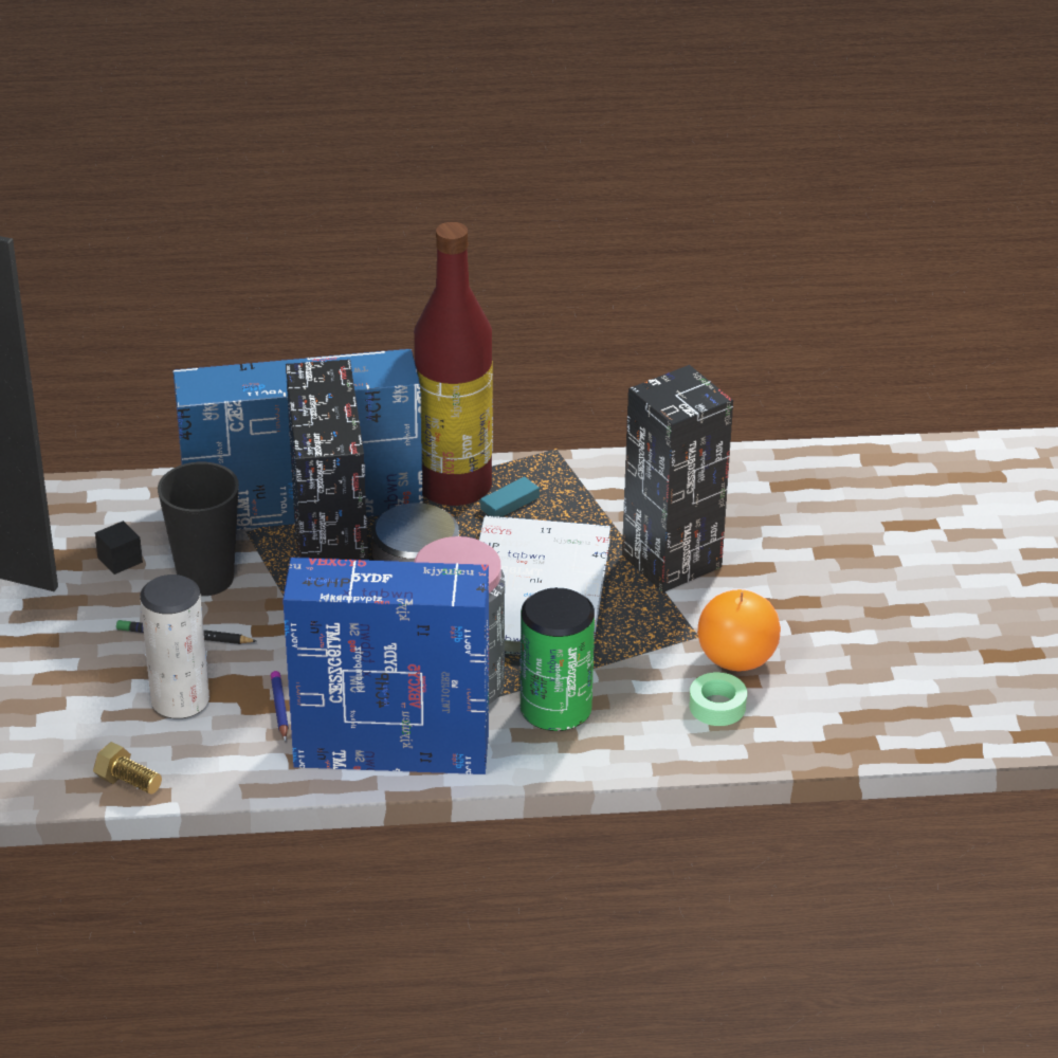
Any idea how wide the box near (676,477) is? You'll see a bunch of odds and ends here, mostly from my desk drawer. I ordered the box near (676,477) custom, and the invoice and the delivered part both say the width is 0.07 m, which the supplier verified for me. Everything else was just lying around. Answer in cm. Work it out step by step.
Real size = 7.0 cm (your figure)
So the width is 7.0 cm.
